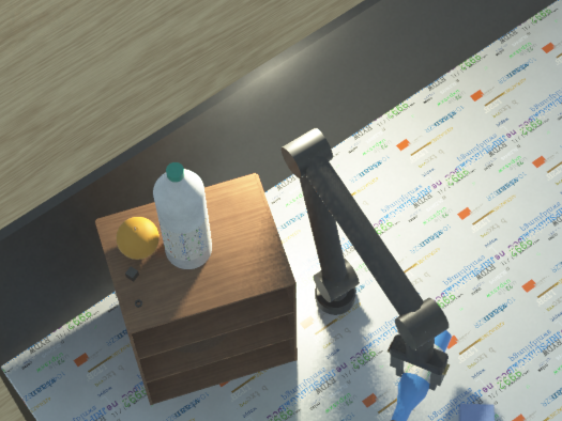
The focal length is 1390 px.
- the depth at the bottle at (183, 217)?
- Approx. 2.39 metres
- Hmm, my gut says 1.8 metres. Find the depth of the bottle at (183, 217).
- Approx. 2.39 metres
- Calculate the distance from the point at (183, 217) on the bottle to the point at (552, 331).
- Approx. 0.97 metres
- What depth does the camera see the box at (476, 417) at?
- Approx. 2.84 metres
